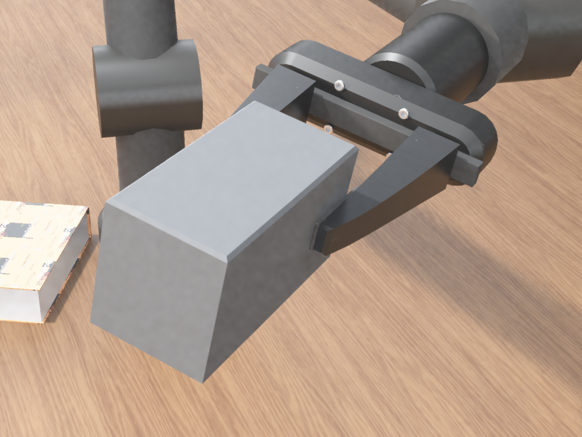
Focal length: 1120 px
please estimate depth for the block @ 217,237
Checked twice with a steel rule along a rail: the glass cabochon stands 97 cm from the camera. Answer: 37.9 cm
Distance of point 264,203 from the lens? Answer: 40.1 cm
